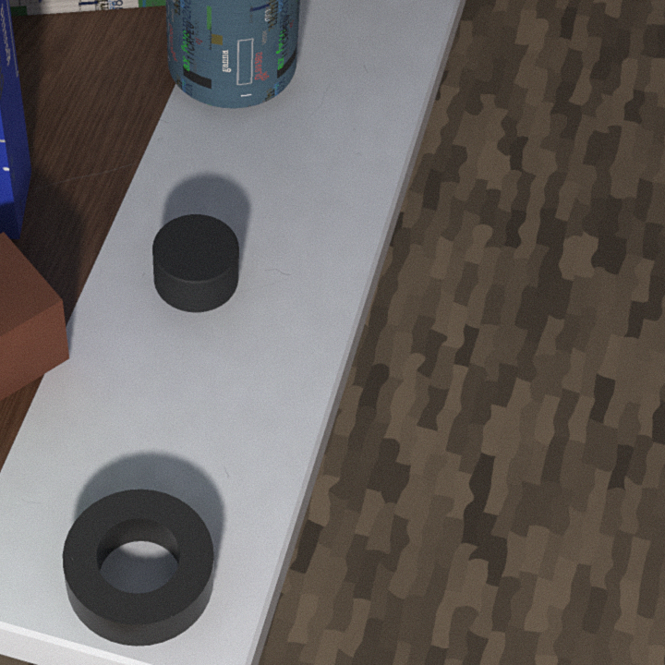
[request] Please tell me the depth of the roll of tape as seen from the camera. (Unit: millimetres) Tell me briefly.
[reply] The roll of tape sits 693 millimeters from the camera.
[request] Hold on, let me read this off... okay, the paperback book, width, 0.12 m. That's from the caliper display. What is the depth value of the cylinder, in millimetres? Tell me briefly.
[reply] The cylinder is at a depth of 754 millimeters.
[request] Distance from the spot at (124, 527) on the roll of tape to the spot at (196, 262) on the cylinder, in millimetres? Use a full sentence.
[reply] Going straight from the spot at (196, 262) on the cylinder to the spot at (124, 527) on the roll of tape covers 125 millimeters.
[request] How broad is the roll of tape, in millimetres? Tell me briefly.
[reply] In reality, the roll of tape is 57 millimeters wide.
